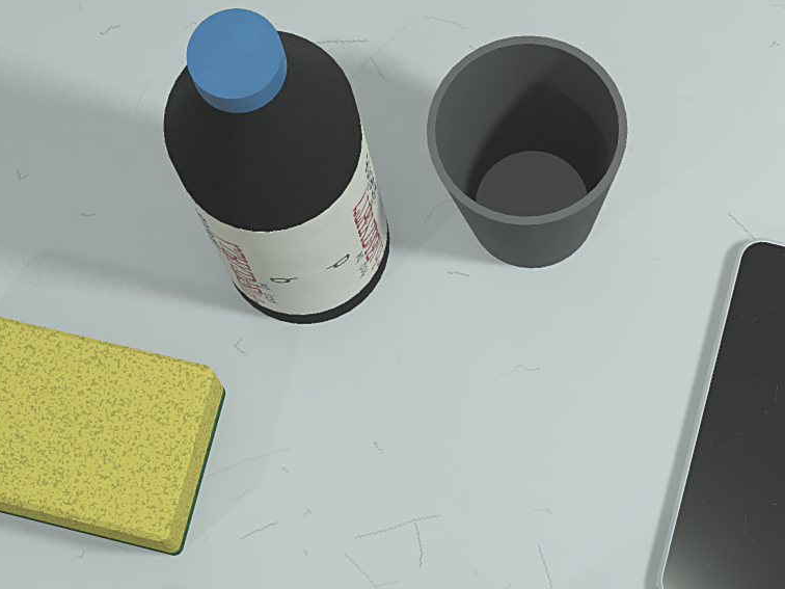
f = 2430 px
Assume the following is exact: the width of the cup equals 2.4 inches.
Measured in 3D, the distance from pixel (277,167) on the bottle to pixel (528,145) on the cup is 6.3 inches.
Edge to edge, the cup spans 2.4 inches.
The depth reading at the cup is 32.5 inches.
